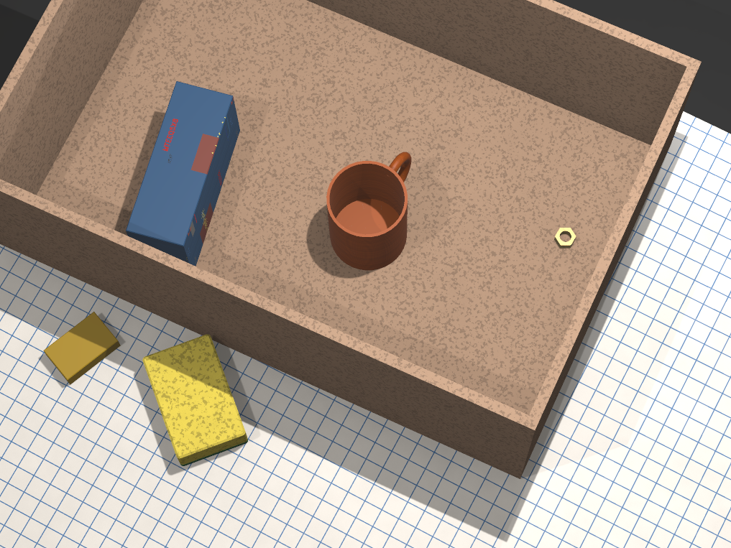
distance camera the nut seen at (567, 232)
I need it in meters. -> approx. 2.05 m
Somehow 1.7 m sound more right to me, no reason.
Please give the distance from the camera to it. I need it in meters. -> approx. 2.05 m
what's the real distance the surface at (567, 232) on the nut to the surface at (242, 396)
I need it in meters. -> approx. 0.38 m
